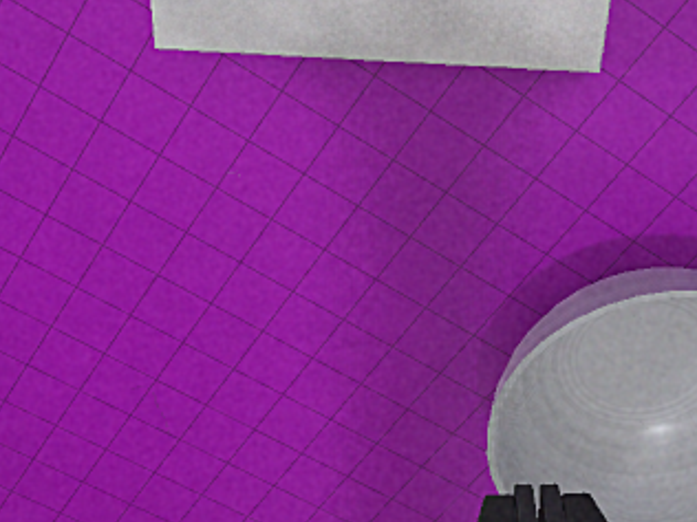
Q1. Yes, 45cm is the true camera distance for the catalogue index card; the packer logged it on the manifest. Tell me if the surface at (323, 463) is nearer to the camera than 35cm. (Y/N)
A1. N

